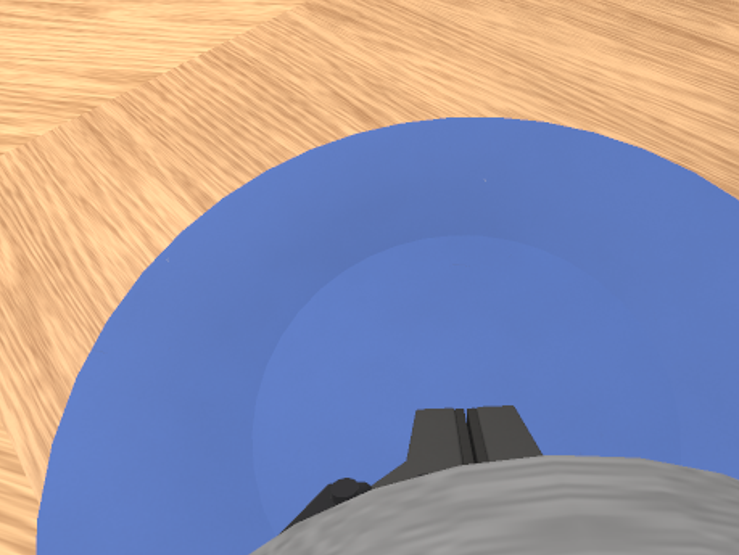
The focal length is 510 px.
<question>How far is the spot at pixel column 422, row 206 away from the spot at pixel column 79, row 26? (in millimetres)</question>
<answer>Around 264 mm</answer>
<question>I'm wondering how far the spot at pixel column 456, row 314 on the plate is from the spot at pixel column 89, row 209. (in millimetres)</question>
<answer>Around 151 mm</answer>
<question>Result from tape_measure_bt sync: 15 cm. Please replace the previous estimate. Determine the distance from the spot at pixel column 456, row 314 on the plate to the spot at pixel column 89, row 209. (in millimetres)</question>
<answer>150 mm</answer>
